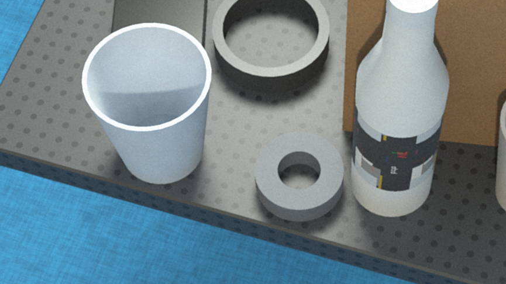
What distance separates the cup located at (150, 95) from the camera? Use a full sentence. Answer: The camera is separated from the cup located at (150, 95) by 89.5 centimetres.
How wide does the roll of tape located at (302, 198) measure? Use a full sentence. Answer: For the roll of tape located at (302, 198), the width is 6.5 centimetres.
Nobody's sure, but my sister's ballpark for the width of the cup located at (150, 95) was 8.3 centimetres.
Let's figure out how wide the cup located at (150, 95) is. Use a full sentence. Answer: For the cup located at (150, 95), the width is 8.4 centimetres.
